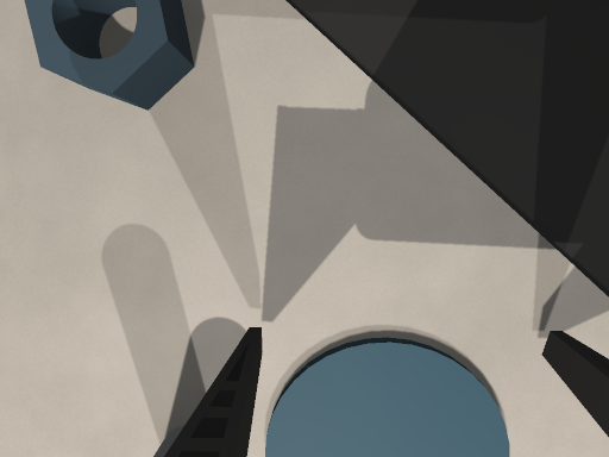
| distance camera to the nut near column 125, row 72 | 9.4 cm |
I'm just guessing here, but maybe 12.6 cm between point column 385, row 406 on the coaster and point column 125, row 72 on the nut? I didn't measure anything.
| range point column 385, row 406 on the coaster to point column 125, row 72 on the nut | 13.8 cm |
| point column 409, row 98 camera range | 11.4 cm |
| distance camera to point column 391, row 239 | 11.7 cm |
